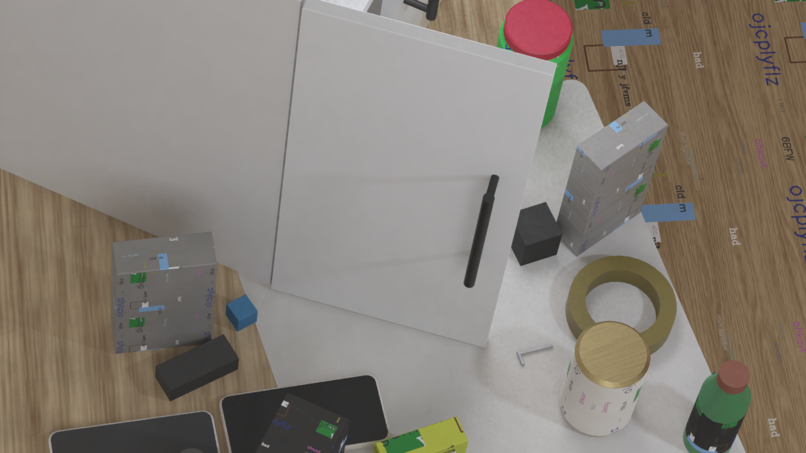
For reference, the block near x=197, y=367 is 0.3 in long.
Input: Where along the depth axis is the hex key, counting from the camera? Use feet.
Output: About 9.2 ft
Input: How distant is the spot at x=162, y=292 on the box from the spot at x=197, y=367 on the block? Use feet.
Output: About 0.3 ft
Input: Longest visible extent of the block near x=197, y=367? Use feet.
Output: About 0.3 ft, going by the photo. Is 0.3 in a typo?
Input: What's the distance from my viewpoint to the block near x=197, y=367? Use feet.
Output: About 8.9 ft
